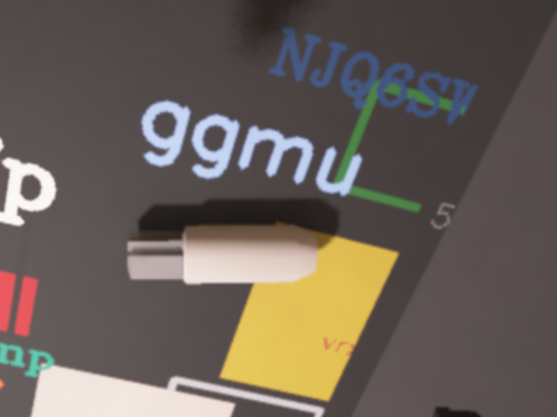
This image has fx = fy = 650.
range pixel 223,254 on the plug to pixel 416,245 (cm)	5.7
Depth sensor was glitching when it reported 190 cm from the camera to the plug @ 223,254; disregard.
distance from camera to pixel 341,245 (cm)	18.9
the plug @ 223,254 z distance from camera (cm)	17.2
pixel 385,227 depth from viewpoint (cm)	18.8
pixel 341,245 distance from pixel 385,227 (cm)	1.3
